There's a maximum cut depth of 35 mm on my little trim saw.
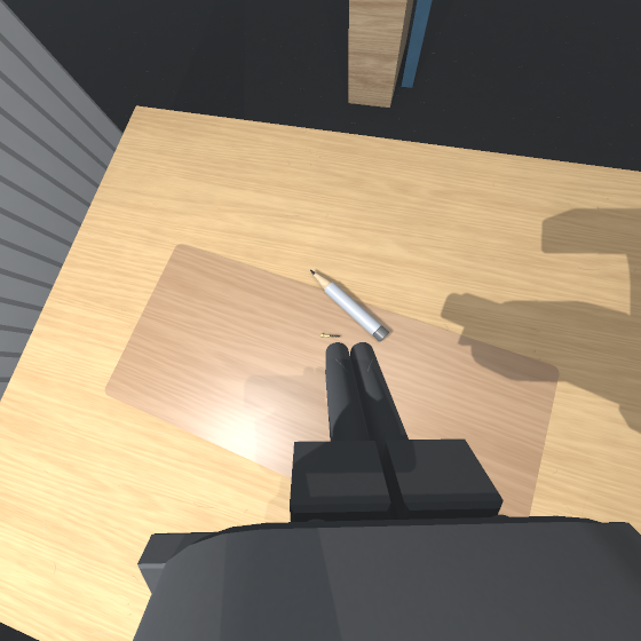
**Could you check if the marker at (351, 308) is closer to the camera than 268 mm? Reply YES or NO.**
NO

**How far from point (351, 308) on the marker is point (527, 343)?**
204 mm

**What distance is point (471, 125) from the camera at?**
1213 mm

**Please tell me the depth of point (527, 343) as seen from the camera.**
314 mm

